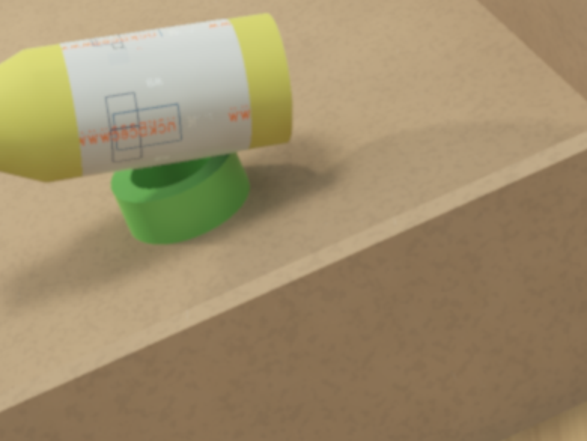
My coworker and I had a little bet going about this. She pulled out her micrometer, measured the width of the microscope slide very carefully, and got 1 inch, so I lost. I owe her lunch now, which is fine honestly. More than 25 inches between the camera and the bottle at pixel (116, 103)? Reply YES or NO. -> NO
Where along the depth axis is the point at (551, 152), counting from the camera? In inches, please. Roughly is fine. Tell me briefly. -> Seen from the camera, the point at (551, 152) lies at a depth of 16 inches.
